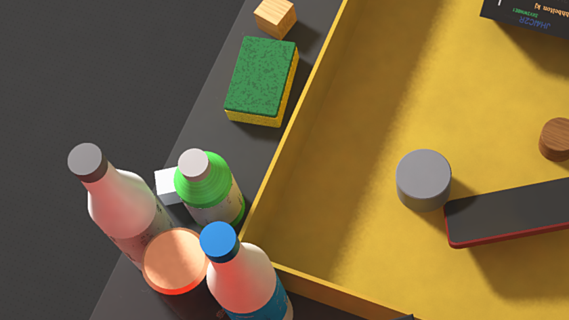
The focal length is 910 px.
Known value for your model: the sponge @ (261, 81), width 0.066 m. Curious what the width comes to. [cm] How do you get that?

Real size = 6.6 cm, as given
There's nothing to calculate: the width is 6.6 cm.
